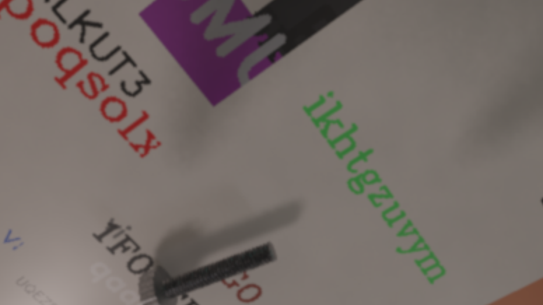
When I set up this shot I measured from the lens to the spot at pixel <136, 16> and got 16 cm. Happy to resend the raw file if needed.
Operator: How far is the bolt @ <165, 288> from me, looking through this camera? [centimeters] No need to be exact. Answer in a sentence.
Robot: That's 20 cm.
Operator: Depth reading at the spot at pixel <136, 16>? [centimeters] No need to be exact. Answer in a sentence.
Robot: The camera is 16 cm from the spot at pixel <136, 16>.
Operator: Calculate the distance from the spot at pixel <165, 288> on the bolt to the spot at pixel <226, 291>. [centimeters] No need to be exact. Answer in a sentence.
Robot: I get 3 cm.
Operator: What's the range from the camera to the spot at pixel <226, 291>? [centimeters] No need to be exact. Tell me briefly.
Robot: Depth: 21 cm.
